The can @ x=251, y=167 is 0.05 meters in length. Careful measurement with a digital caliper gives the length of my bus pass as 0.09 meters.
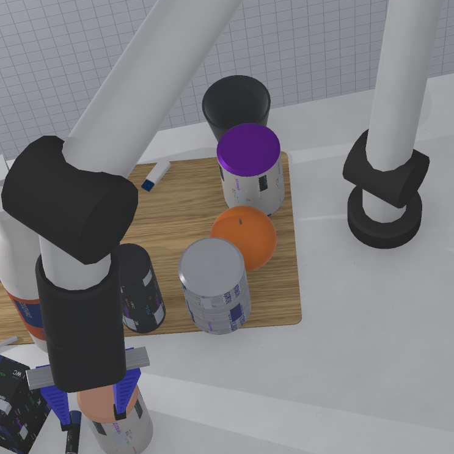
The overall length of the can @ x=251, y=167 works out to 0.05 meters.
